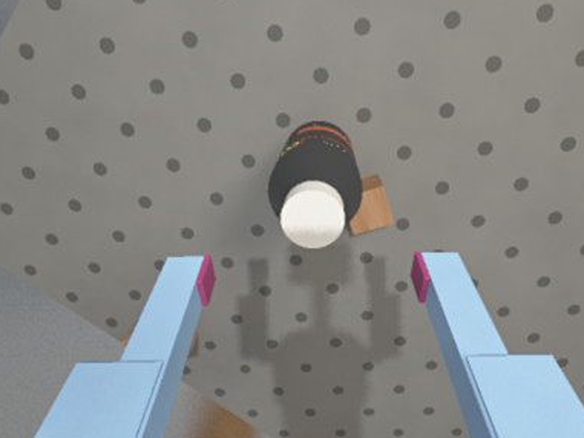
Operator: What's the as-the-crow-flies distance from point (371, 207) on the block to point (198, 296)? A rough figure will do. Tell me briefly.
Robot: The distance is about 0.16 m.
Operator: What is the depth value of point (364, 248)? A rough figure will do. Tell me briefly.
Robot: 0.31 m.
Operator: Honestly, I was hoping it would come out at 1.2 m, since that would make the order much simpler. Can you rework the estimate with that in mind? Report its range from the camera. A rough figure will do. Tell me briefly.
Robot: Maybe 0.31 m.
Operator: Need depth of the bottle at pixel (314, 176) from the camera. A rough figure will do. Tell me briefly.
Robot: 0.18 m, roughly.
